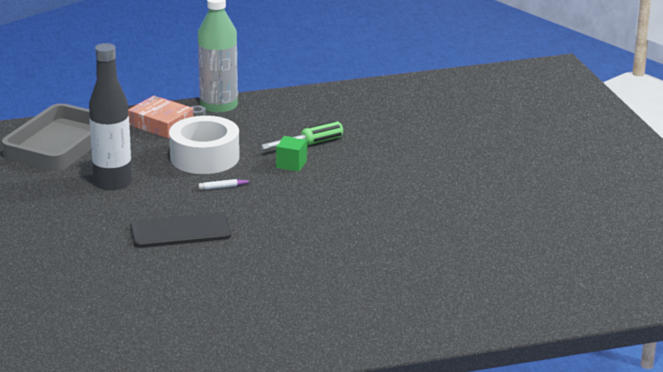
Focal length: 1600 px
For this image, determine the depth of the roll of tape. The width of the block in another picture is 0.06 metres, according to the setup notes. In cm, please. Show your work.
Real size ≈ 10.8 cm
Edge pixels: (170, 145), (238, 144)
Apparent size = √((238 − 170)² + (145 − 144)²) = 68 px
Depth = focal length × real size / apparent size = 1600 × 10.8 / 68 = 254.1 cm
